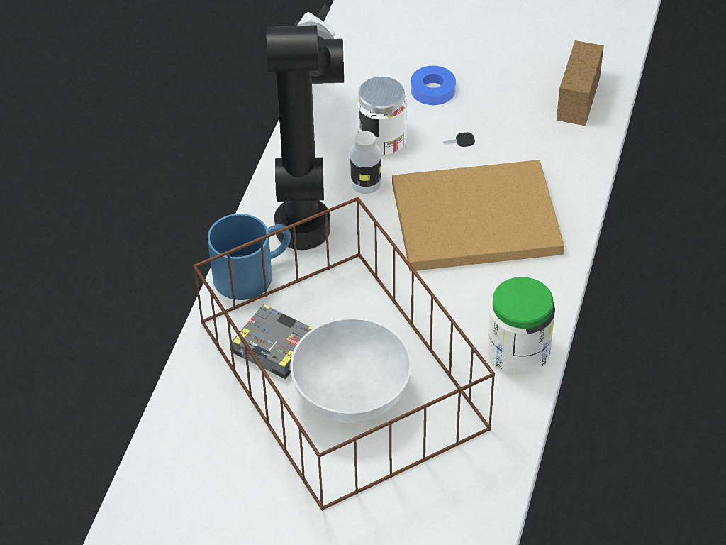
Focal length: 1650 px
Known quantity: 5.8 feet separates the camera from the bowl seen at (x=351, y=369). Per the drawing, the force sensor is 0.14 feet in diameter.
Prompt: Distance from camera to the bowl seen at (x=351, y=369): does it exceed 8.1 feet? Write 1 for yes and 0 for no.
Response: 0

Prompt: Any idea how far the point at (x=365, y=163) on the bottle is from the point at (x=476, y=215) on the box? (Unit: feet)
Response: Straight line: 0.5 feet.

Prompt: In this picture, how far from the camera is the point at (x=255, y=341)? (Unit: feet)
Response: That's 5.8 feet.

